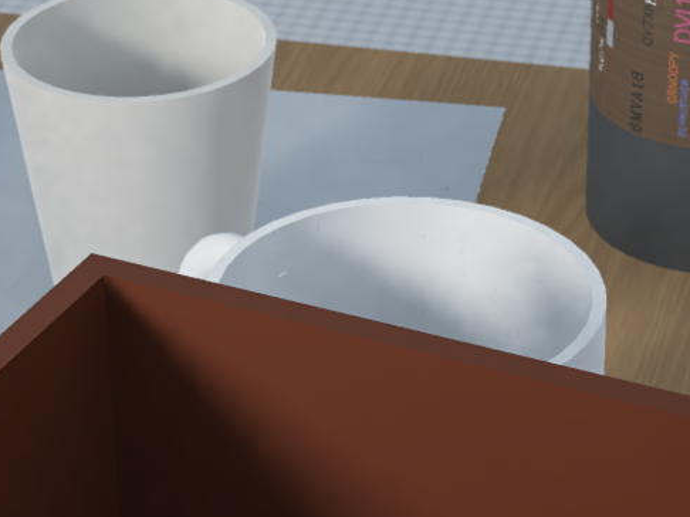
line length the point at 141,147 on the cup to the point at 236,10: 6.3 centimetres
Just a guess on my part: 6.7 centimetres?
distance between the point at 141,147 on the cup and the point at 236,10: 6.3 centimetres
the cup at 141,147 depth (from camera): 72.2 centimetres
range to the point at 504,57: 296.3 centimetres
